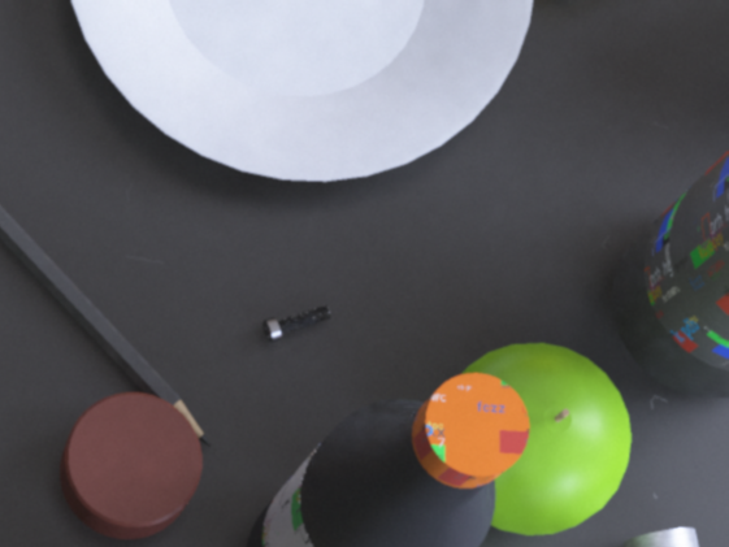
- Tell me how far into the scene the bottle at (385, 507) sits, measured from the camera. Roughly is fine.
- Roughly 71 cm from the viewpoint.
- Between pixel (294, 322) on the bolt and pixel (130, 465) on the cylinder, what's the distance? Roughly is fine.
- That's roughly 9 cm.
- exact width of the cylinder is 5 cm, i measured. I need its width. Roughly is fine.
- The stated value is 5 cm.
